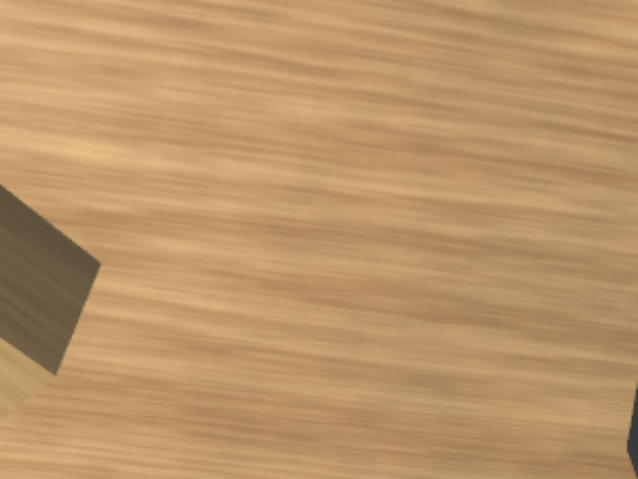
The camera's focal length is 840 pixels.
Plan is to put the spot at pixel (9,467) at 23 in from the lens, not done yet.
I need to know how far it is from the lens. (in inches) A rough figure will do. 16
